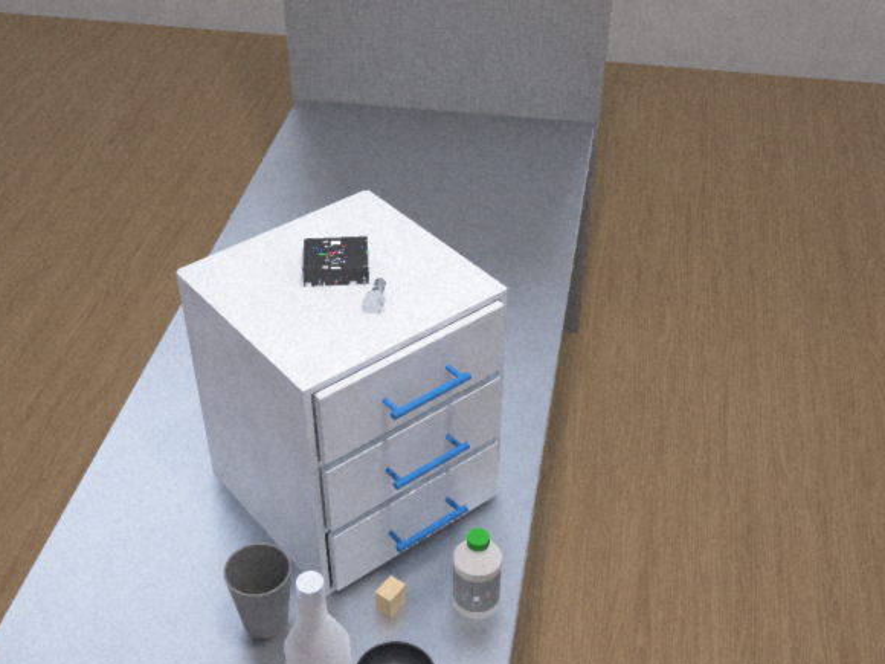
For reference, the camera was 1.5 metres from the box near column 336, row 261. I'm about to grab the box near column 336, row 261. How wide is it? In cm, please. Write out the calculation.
Distance = 150.0 cm (as stated)
Opposite edges: (302, 262), (367, 259)
Size in pixels = √((367 − 302)² + (262 − 259)²) = 65 px
Focal length ≈ 1150 px
Real size = distance × size in pixels / focal length = 150.0 × 65 / 1150 = 8.5 cm
